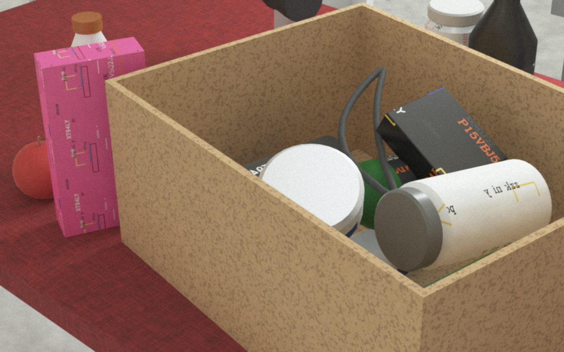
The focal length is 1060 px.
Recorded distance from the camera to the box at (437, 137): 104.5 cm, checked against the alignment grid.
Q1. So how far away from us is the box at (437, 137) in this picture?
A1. 104.5 cm.

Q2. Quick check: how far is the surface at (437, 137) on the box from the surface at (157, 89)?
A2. 29.9 cm.

